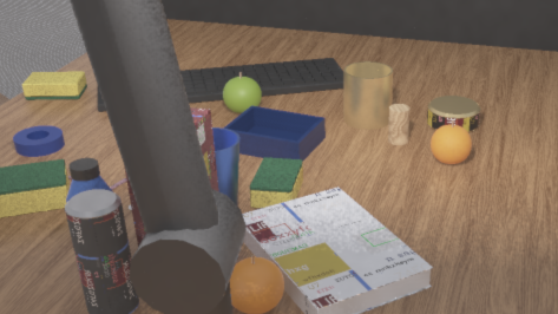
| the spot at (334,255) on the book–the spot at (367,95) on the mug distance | 40 cm |
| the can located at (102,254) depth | 75 cm |
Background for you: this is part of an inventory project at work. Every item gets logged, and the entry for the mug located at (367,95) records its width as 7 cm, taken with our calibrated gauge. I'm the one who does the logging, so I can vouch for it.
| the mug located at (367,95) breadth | 7 cm |
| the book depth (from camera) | 83 cm |
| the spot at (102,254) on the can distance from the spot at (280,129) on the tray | 48 cm |
